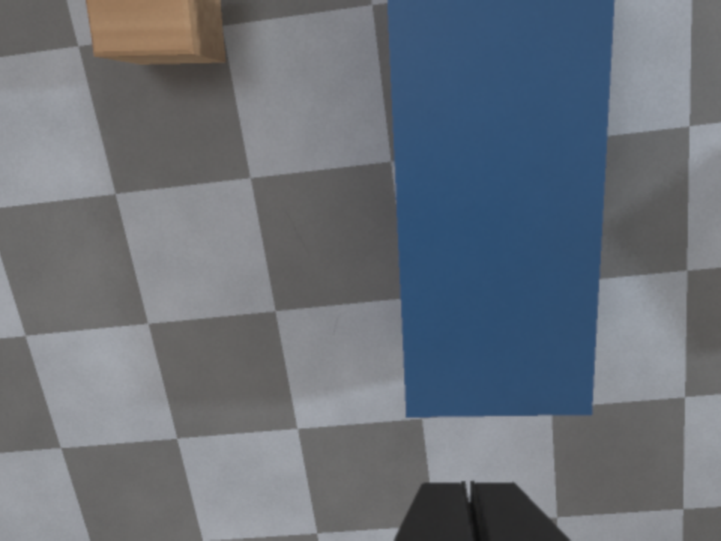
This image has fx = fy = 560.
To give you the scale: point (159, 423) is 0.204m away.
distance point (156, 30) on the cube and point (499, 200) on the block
0.094m
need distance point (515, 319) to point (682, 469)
0.107m
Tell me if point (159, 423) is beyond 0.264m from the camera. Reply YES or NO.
NO
